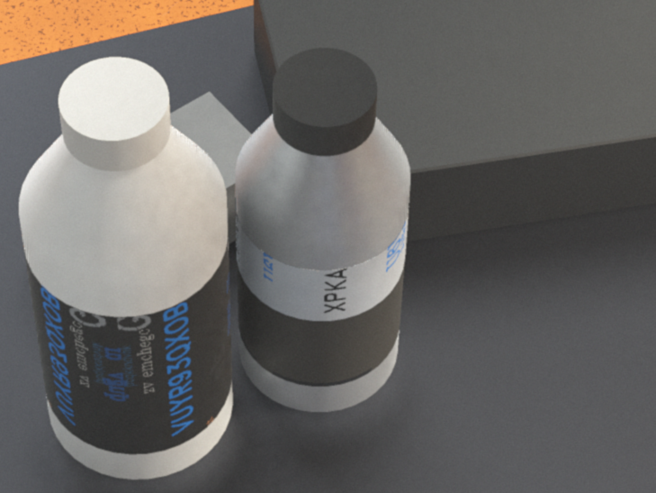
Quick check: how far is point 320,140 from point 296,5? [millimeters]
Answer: The distance from point 320,140 to point 296,5 is 157 mm.
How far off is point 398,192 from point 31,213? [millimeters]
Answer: Taking depth into account, point 31,213 and point 398,192 are 109 mm apart.
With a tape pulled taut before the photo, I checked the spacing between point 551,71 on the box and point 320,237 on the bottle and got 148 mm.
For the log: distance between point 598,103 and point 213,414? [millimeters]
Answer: The straight-line distance between point 598,103 and point 213,414 is 171 mm.
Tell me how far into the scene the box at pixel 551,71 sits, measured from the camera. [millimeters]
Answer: The depth of the box at pixel 551,71 is 765 mm.
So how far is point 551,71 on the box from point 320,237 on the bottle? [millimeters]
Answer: Going straight from point 551,71 on the box to point 320,237 on the bottle covers 148 mm.
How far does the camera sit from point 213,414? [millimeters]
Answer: The camera is separated from point 213,414 by 703 mm.
